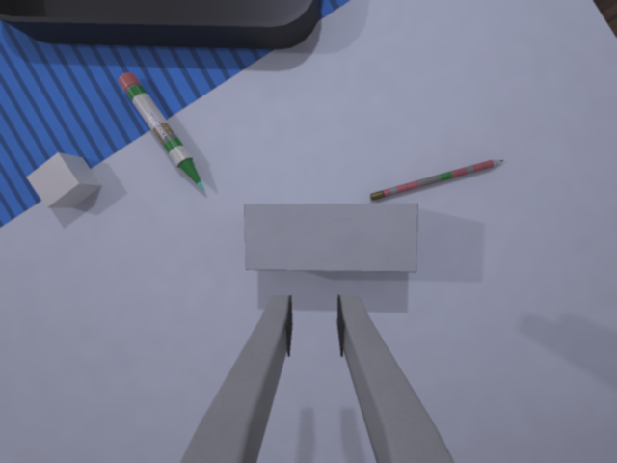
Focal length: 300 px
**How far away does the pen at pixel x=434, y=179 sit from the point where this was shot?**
10.5 inches

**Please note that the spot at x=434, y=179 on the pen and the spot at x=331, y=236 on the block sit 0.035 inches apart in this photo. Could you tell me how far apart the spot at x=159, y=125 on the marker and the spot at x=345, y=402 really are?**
12.7 inches

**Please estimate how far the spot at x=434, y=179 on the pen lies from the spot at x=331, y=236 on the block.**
It looks closer to 4.6 inches, so I'd double-check that 0.035 inches.

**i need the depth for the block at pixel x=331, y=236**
9 inches

